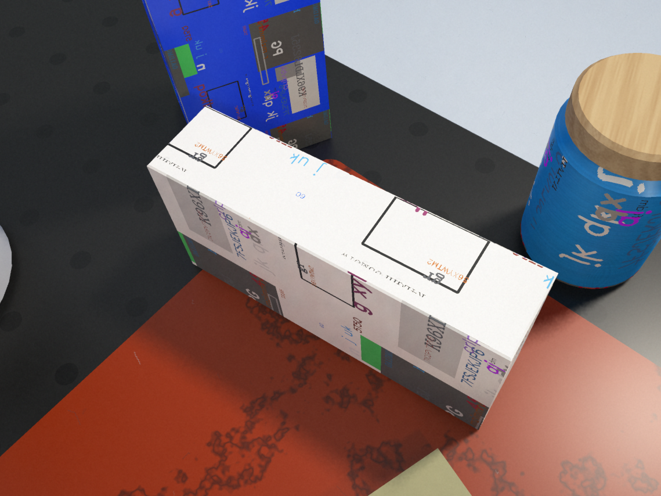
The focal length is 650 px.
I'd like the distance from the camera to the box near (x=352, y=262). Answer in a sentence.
Relative to the camera, the box near (x=352, y=262) sits at a depth of 24.2 cm.

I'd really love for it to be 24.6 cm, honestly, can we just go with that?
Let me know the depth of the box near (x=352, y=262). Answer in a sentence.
The camera is separated from the box near (x=352, y=262) by 24.2 cm.

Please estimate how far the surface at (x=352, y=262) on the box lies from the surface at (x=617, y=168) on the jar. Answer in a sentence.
The straight-line distance between the surface at (x=352, y=262) on the box and the surface at (x=617, y=168) on the jar is 10.8 cm.

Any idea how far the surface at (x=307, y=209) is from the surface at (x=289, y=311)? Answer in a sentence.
In the real scene, the surface at (x=307, y=209) and the surface at (x=289, y=311) are separated by 7.3 cm, point to point.

